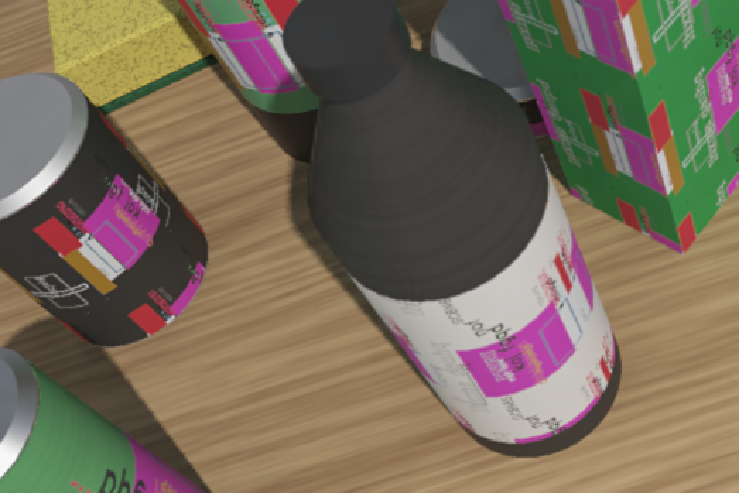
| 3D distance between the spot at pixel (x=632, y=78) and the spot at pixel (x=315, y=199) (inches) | 4.4 |
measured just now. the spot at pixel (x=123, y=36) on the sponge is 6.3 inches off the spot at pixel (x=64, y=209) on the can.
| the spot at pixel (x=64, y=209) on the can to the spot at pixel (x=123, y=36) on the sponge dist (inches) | 6.3 |
